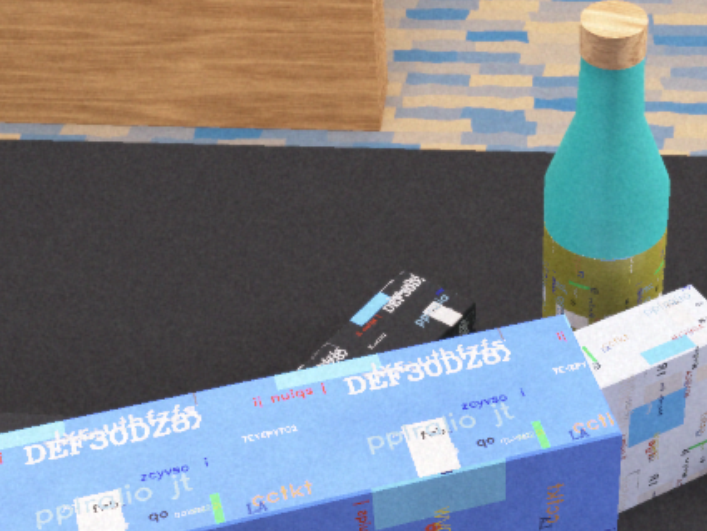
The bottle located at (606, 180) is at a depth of 80.7 centimeters.
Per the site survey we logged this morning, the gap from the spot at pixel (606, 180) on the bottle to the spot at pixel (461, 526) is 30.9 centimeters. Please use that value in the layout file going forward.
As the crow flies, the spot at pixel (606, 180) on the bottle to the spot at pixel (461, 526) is 30.9 centimeters.
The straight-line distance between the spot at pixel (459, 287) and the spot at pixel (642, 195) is 18.6 centimeters.
